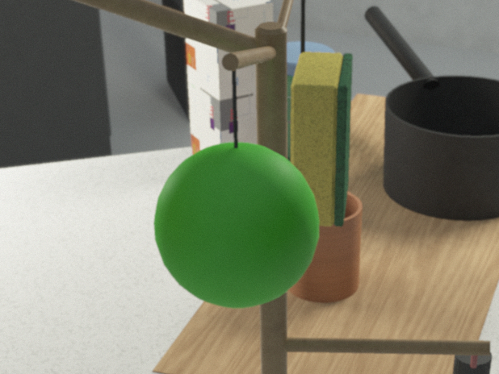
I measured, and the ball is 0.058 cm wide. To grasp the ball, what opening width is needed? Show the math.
0.058 cm can't be right, so I'll go by the picture.
Distance: about 44.1 cm
Edge pixels: (153, 225), (318, 225)
Apparent span = 318 - 153 = 165 px
Focal length: about 1120 px
Actual span = distance * apparent span / focal length = 44.1 * 165 / 1120 = 6.5 cm
